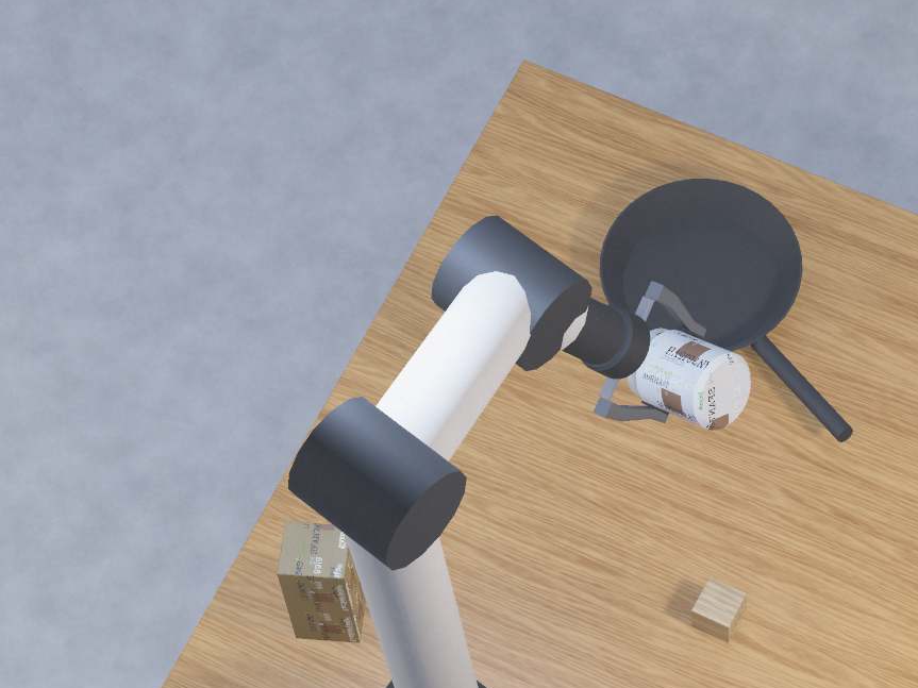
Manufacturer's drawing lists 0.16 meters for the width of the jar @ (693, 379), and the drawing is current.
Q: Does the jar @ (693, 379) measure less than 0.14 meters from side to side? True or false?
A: false
